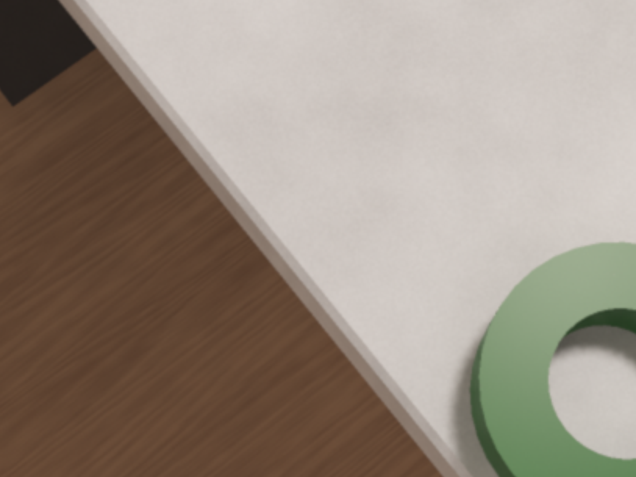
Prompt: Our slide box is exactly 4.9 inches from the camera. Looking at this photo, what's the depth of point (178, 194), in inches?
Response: 44

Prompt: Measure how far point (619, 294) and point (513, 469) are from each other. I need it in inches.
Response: 1.7

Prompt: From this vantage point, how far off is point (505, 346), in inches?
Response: 9.9

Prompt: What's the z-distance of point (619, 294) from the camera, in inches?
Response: 10

